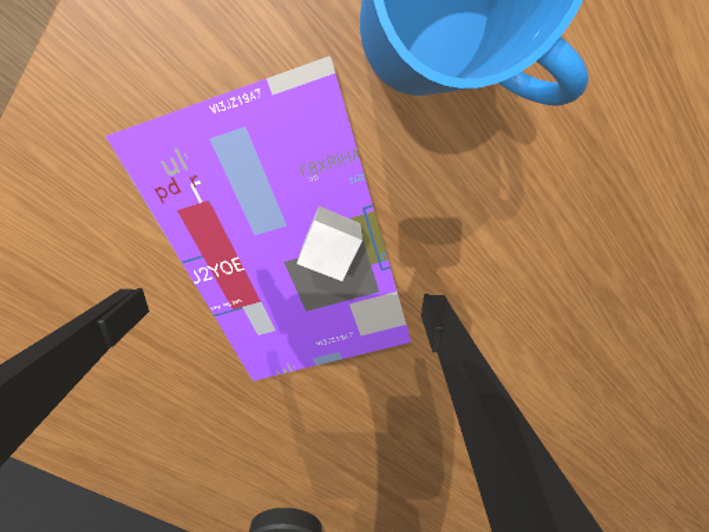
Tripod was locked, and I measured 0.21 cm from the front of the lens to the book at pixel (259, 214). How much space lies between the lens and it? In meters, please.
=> About 0.213 meters, going by the photo. Is 0.21 cm a typo?
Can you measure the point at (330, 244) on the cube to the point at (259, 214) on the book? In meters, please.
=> Roughly 0.057 meters in a straight line.
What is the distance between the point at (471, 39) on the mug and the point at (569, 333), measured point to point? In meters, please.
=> It's about 0.241 meters.
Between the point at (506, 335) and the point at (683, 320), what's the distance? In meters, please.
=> That's roughly 0.15 meters.
